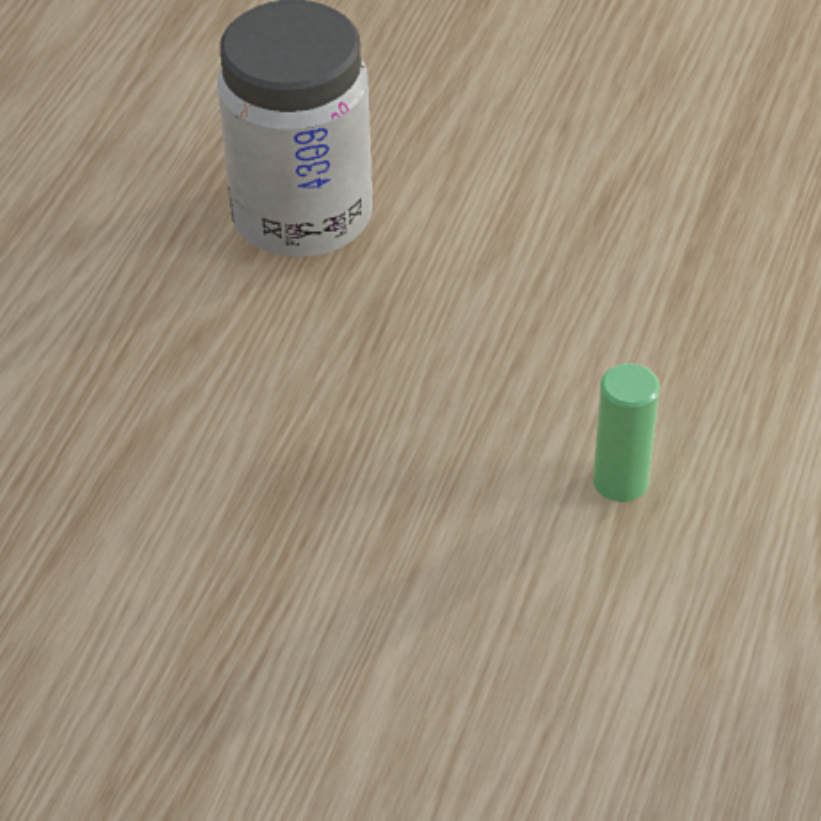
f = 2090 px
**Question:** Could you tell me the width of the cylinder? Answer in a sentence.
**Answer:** Edge to edge, the cylinder spans 2 centimeters.

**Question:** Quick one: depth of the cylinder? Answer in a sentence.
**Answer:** Seen from the camera, the cylinder lies at a depth of 77 centimeters.

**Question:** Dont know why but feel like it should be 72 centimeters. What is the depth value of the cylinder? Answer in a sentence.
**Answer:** Seen from the camera, the cylinder lies at a depth of 77 centimeters.

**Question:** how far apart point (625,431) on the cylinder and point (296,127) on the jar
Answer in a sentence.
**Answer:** The distance from point (625,431) on the cylinder to point (296,127) on the jar is 18 centimeters.

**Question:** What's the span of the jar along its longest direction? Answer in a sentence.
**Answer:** Along its longest axis, the jar measures 11 centimeters.

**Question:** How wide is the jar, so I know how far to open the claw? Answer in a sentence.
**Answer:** For the jar, the width is 6 centimeters.

